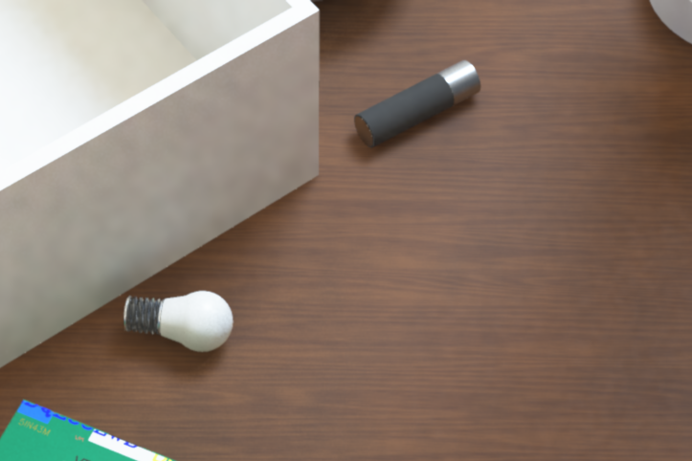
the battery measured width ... 0.7 in
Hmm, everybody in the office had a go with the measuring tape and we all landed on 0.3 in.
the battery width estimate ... 0.3 in
